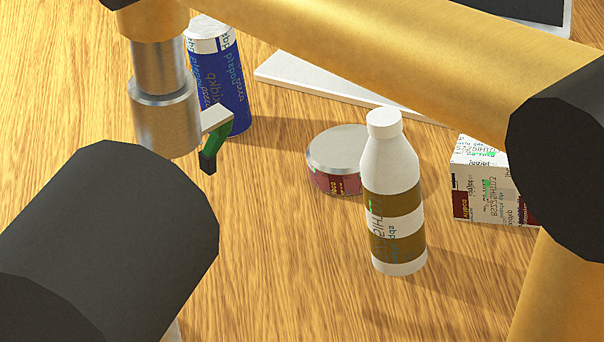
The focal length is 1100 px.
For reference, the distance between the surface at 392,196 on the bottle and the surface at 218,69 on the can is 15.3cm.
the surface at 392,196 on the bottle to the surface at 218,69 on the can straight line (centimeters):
15.3
